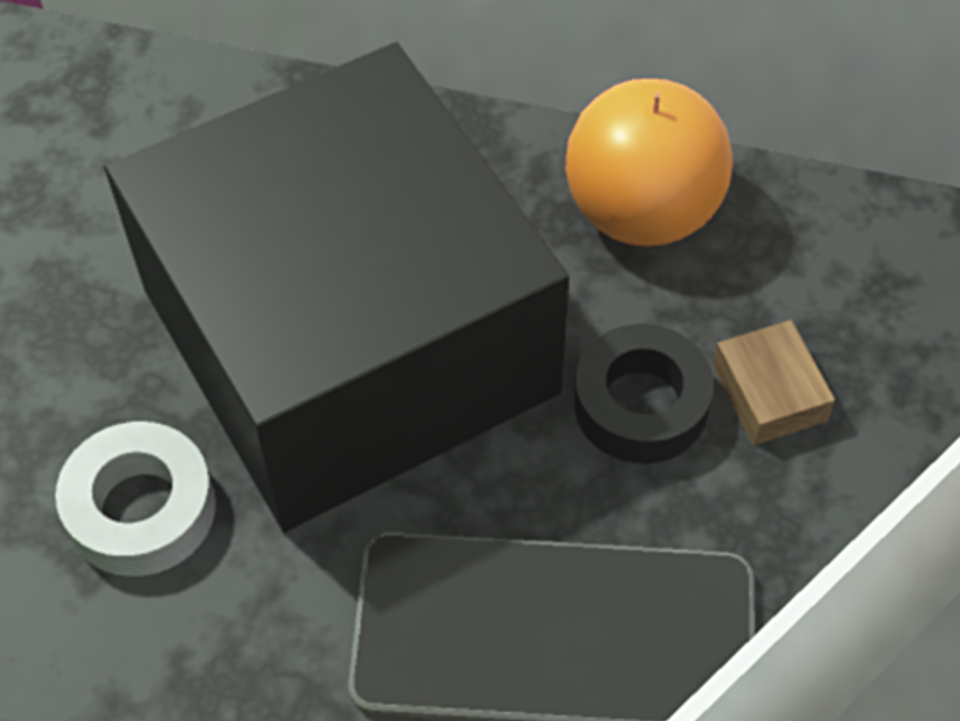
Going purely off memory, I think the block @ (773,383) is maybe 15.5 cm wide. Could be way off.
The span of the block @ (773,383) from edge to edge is 3.8 cm.
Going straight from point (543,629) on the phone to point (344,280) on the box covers 15.2 cm.
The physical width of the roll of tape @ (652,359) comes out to 5.6 cm.
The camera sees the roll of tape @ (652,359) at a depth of 66.9 cm.
